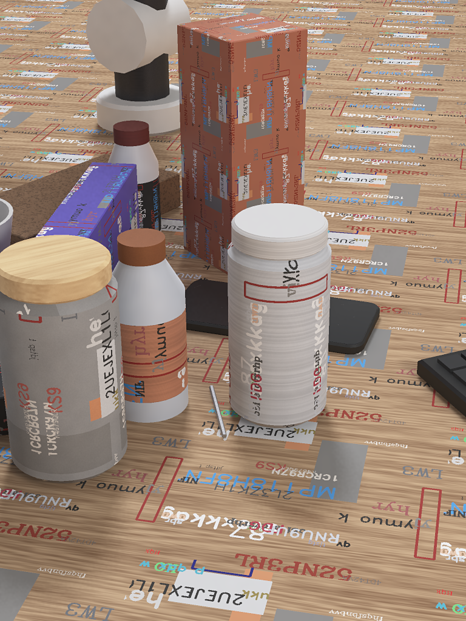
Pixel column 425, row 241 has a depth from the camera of 0.98m.
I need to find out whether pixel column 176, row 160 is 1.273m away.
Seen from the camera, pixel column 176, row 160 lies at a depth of 1.178m.
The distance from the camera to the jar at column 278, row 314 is 0.671m.
